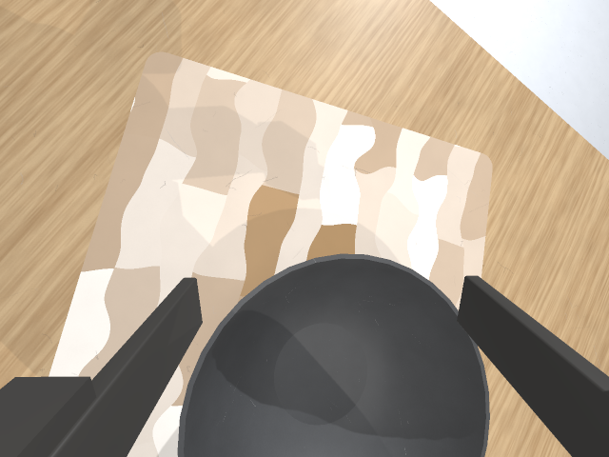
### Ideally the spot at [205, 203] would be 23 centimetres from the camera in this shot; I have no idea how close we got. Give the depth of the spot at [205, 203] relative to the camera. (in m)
0.226

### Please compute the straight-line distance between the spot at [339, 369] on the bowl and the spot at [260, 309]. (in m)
0.093

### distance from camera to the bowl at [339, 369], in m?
0.232

